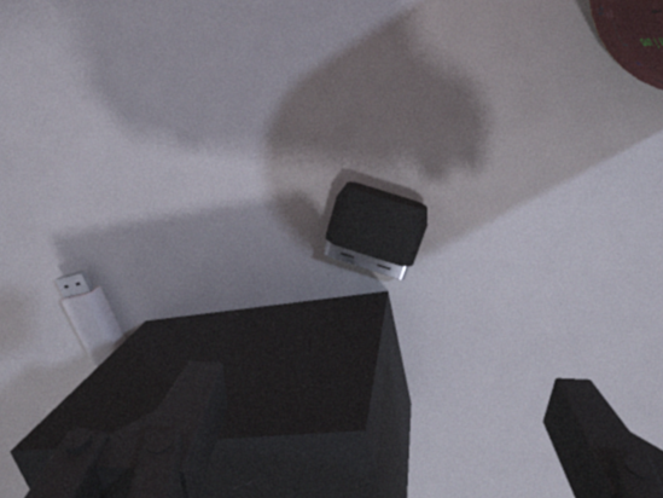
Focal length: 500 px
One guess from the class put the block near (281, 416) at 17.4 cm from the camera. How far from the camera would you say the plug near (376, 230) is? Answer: 17.9 cm
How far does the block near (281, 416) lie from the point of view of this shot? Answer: 14 cm
